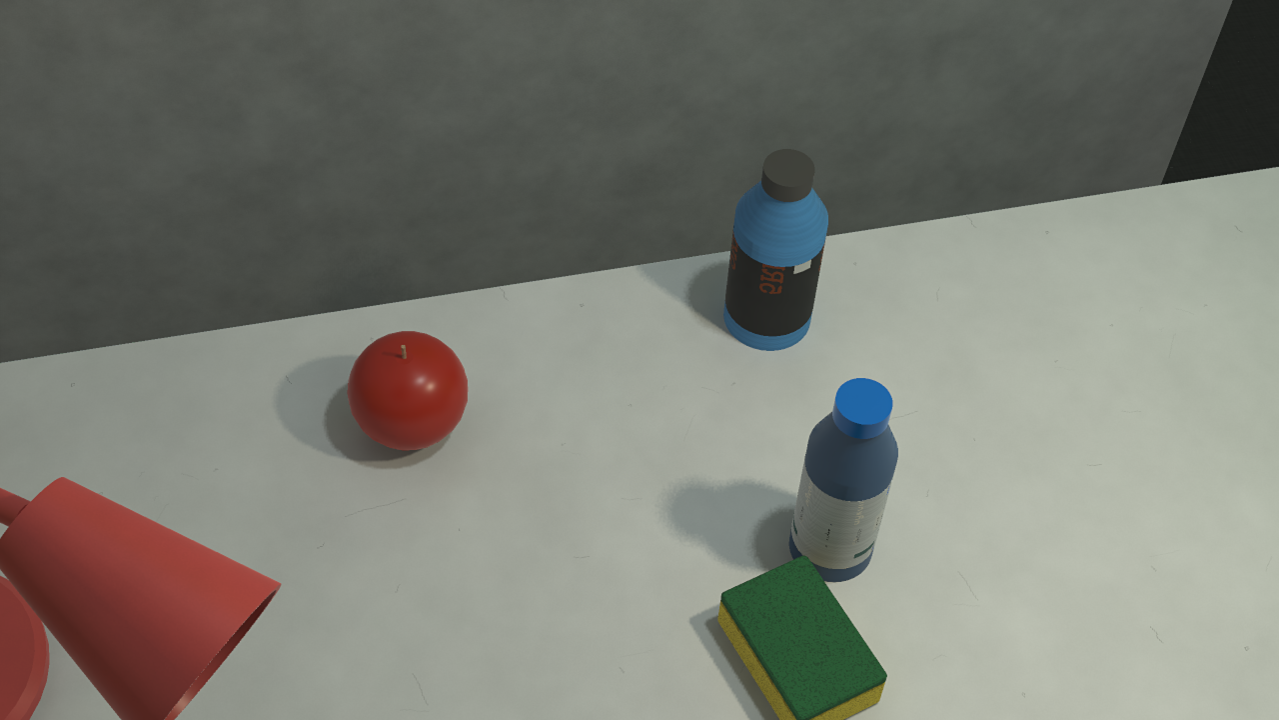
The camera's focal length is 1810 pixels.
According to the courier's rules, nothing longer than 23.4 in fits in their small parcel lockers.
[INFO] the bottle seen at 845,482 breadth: 1.9 in
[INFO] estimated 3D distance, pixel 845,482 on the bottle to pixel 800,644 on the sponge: 3.7 in
